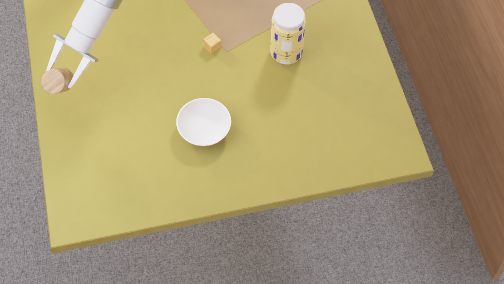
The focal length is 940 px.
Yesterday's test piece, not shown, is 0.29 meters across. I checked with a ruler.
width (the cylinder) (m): 0.06
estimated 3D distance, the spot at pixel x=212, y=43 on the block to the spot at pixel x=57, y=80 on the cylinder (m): 0.38
